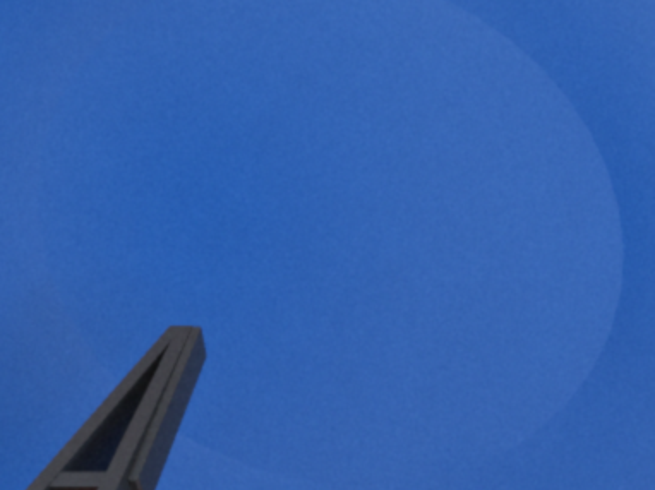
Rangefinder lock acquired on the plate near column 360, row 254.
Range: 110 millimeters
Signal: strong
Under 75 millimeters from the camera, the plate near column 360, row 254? No.
